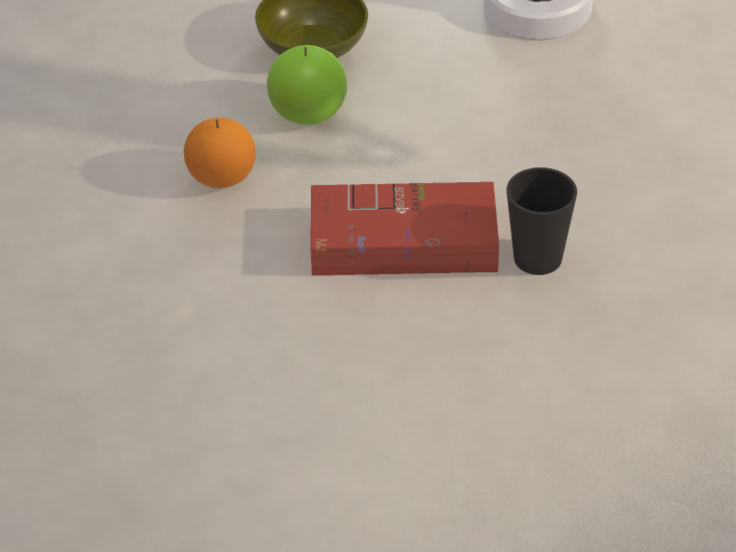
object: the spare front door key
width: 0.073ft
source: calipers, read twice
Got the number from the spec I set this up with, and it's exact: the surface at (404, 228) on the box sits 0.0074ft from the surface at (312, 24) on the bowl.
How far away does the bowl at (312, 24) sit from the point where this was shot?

Around 7.7ft

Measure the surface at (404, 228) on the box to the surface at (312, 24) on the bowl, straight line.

0.0074ft can't be right. It looks like about 1.2ft.

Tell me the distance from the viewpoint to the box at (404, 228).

Around 6.8ft

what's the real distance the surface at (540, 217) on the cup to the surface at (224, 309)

Around 1ft

